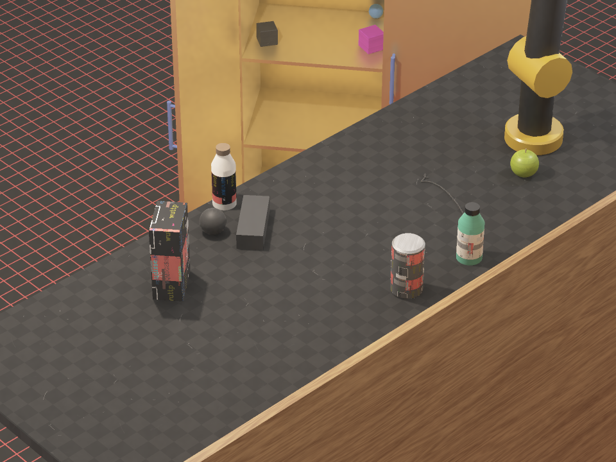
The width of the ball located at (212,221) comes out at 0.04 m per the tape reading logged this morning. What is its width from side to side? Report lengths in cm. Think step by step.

Real size = 4.0 cm, as given
So the width is 4.0 cm.
